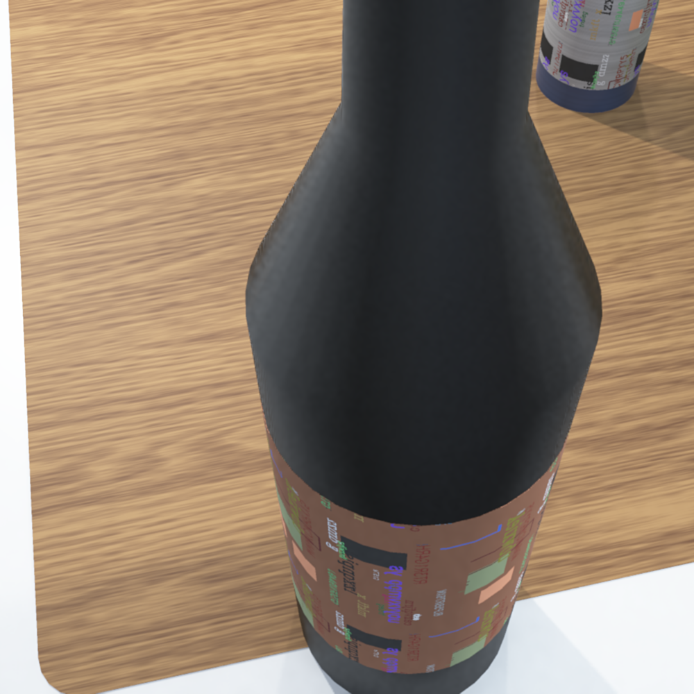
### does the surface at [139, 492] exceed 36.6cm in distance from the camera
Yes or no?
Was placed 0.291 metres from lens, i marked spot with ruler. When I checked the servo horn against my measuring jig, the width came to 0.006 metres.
No

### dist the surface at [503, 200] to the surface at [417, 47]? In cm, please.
2.6cm

